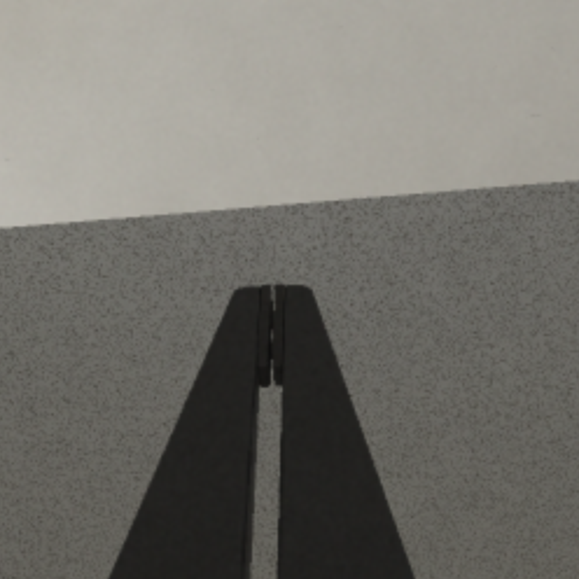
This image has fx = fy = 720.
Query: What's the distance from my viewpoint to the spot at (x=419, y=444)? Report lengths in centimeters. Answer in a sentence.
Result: The camera sees the spot at (x=419, y=444) at a depth of 215.8cm.
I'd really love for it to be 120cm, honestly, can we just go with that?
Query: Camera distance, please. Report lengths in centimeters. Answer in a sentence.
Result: The range from the camera to the spot at (x=419, y=444) is 215.8cm.
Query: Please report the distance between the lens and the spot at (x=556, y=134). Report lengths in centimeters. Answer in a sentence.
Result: The distance between the lens and the spot at (x=556, y=134) is 43.8cm.
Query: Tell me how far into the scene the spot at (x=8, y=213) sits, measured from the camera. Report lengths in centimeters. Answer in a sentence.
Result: The spot at (x=8, y=213) sits 48.1cm from the camera.
